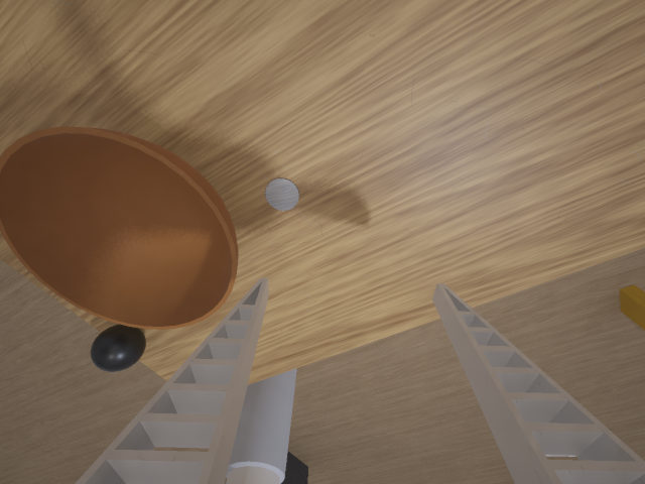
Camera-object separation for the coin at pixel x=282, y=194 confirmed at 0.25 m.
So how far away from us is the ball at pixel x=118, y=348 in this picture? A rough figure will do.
0.3 m
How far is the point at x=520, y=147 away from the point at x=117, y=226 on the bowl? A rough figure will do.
0.37 m
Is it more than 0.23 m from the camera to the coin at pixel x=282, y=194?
yes
